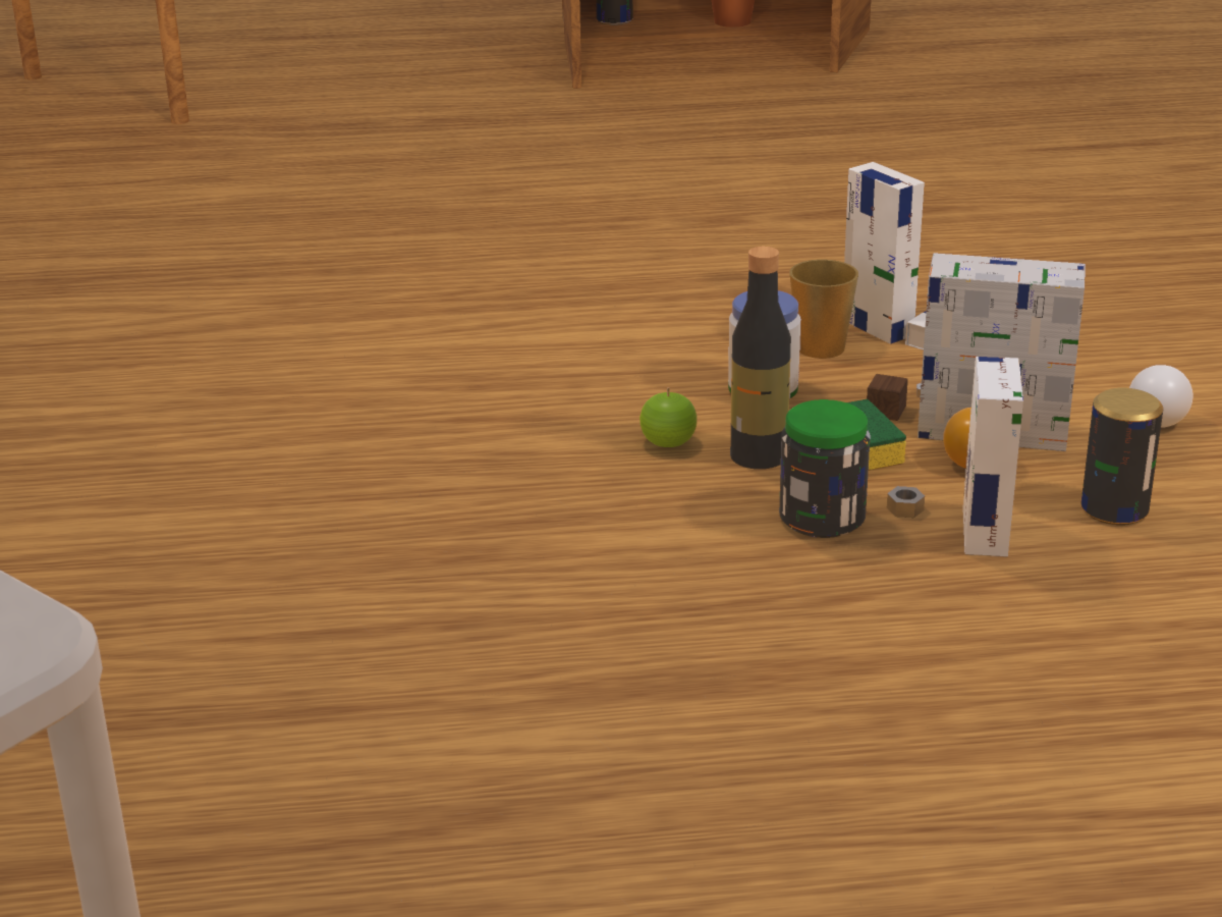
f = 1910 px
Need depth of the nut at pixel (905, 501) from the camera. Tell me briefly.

About 1.89 meters.

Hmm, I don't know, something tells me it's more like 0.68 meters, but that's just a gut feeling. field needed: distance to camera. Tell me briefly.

It's 1.89 meters away.

